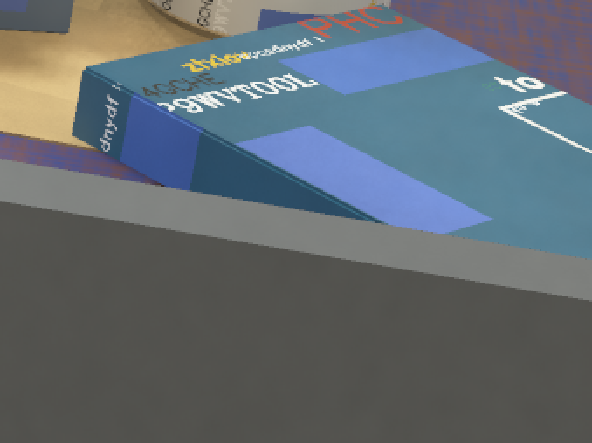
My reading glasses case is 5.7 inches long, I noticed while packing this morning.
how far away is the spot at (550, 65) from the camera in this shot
approximately 47.5 inches
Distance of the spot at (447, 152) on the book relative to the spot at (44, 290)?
approximately 15.3 inches
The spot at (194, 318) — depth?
approximately 26.7 inches
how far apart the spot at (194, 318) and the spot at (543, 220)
approximately 13.8 inches
